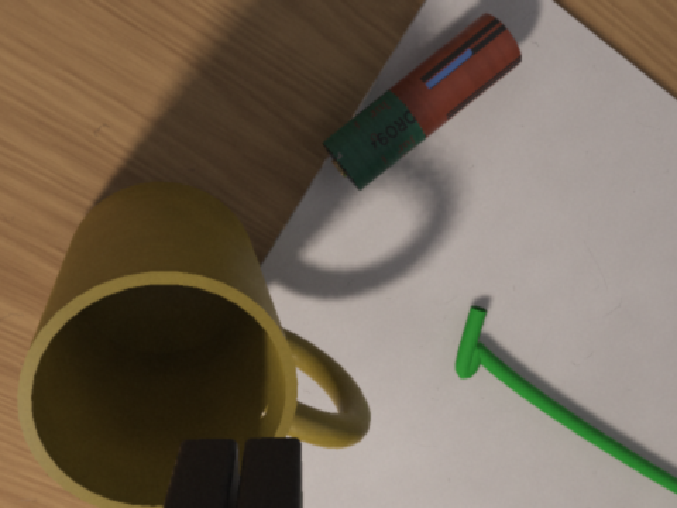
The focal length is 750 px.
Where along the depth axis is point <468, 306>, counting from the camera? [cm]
29.7 centimeters
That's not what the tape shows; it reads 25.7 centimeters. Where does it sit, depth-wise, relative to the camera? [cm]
25.7 centimeters
